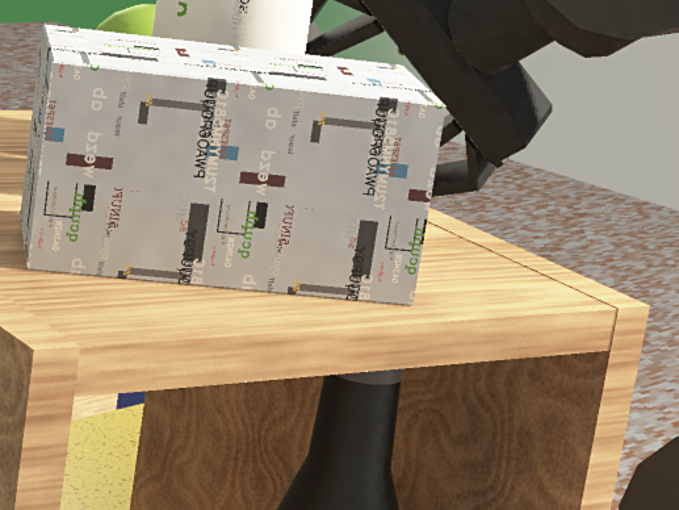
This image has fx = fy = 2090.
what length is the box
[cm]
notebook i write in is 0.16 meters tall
14.2 centimeters.

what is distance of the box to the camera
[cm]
70.3 centimeters.

